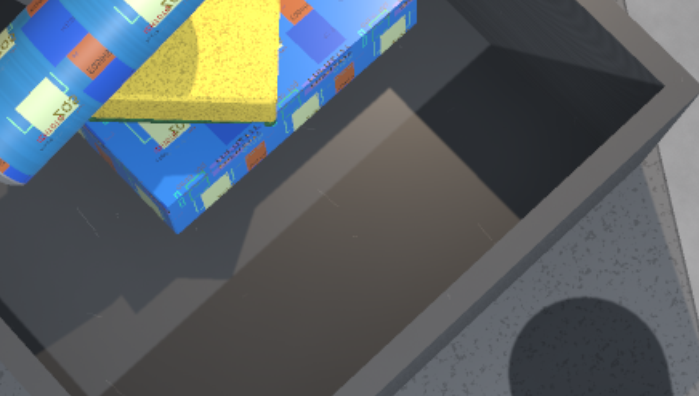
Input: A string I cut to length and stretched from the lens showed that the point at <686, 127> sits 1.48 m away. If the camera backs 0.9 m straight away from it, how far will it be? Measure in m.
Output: 2.38 m.
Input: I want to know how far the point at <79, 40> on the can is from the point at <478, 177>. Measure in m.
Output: 0.201 m.
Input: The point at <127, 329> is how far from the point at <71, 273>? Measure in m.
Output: 0.034 m.
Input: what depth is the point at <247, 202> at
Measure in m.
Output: 0.703 m.
